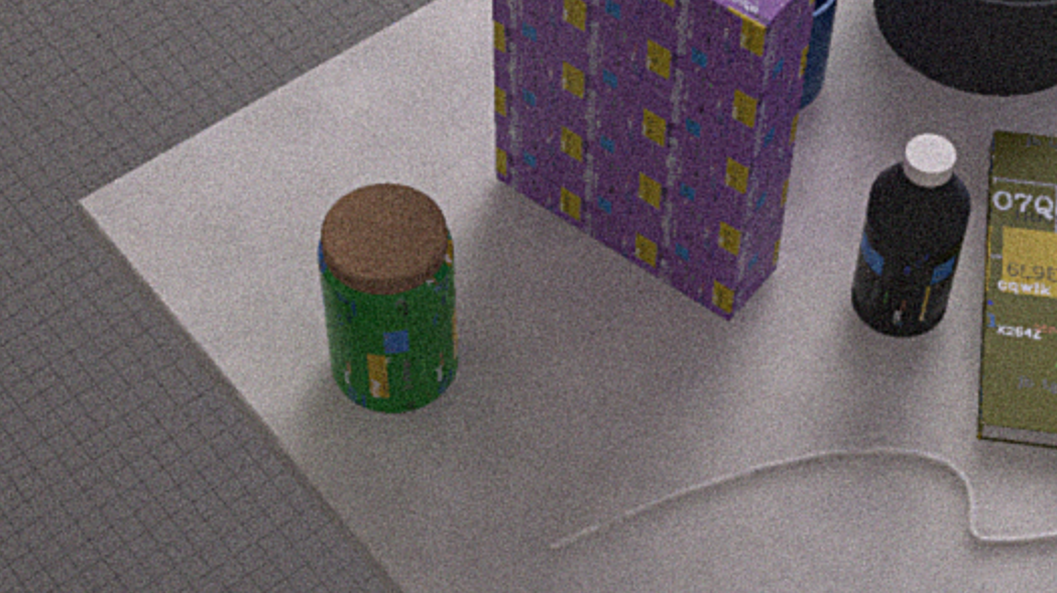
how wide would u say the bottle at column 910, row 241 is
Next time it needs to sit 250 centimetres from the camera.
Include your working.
Distance ≈ 142.2 cm
Edges: (864, 223), (960, 247)
Size in the image = sqrt((960 - 864)^2 + (247 - 223)^2) = 99 px
Focal length ≈ 2310 px
Real size = distance * size in the image / focal length = 142.2 * 99 / 2310 = 6.1 cm
